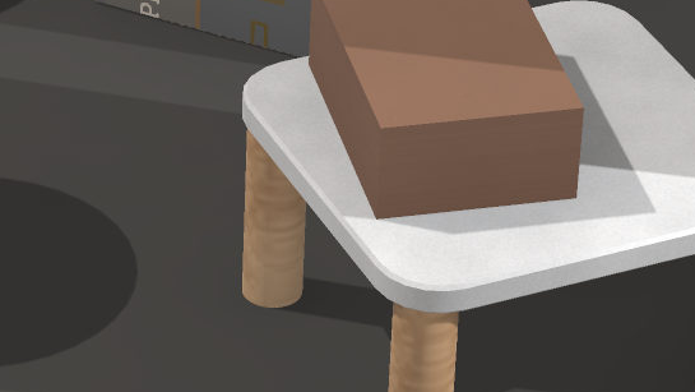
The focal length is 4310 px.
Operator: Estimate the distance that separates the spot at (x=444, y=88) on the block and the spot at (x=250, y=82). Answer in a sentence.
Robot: In the real scene, the spot at (x=444, y=88) on the block and the spot at (x=250, y=82) are separated by 2.6 inches, point to point.
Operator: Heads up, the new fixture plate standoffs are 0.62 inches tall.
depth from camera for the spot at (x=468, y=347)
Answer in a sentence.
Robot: The distance between the lens and the spot at (x=468, y=347) is 43 inches.
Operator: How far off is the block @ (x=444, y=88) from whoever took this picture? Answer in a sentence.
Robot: Seen from the camera, the block @ (x=444, y=88) lies at a depth of 40.5 inches.
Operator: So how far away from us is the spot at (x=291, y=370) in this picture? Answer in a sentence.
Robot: The spot at (x=291, y=370) sits 42.6 inches from the camera.
